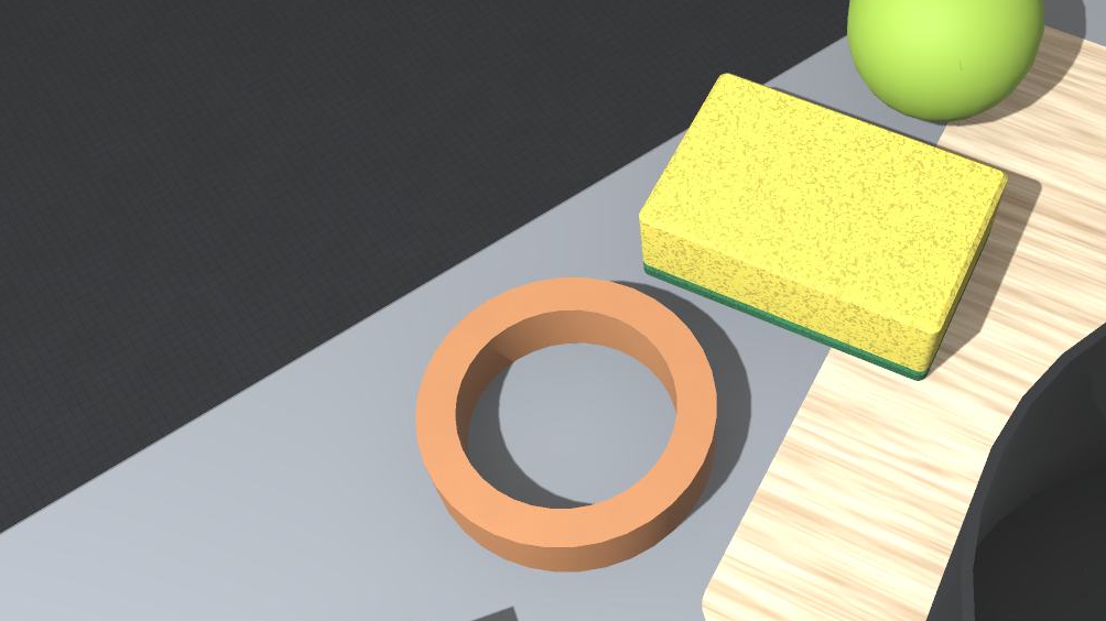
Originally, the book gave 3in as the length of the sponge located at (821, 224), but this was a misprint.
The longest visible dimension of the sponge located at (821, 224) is 5in.
